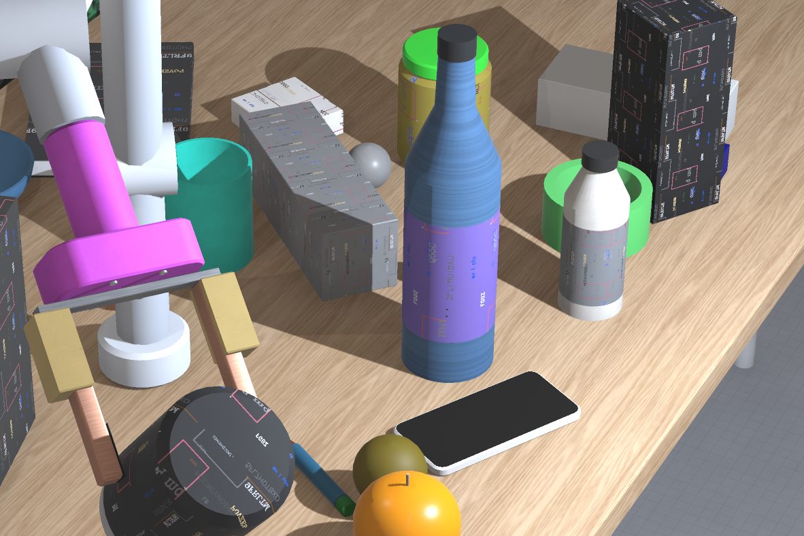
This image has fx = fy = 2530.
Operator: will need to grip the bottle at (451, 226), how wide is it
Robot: I'd estimate 0.07 metres.
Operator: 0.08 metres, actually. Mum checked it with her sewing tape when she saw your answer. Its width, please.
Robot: 0.08 metres wide.
